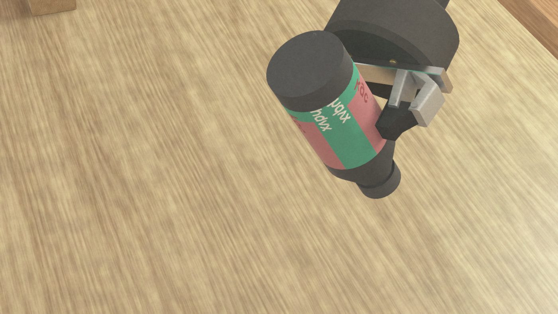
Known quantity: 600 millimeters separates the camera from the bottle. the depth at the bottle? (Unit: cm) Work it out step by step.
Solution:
Distance ≈ 60.0 cm (given)
There's nothing to calculate: the depth is 60.0 cm.
